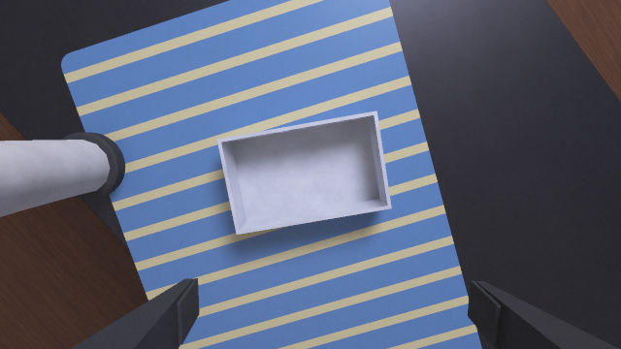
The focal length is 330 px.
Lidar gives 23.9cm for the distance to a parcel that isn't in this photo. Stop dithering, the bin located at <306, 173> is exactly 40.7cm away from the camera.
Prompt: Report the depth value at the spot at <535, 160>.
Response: 40.6cm

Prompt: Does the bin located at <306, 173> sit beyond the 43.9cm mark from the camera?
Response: no

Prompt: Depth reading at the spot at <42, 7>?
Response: 39.2cm

